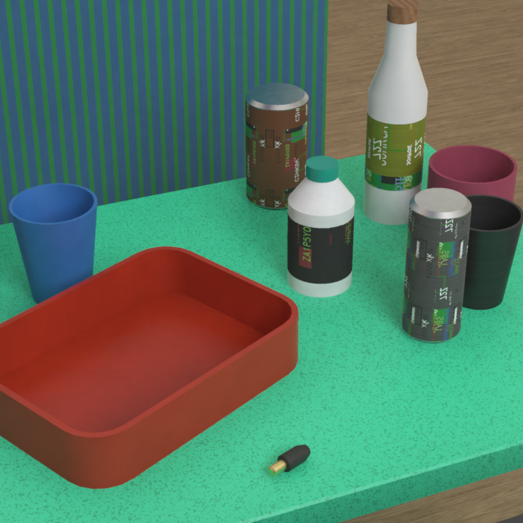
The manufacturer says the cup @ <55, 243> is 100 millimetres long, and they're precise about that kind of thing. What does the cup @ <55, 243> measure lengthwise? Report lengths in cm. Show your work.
Actual span ≈ 10.0 cm (as stated)
So the length is 10.0 cm.
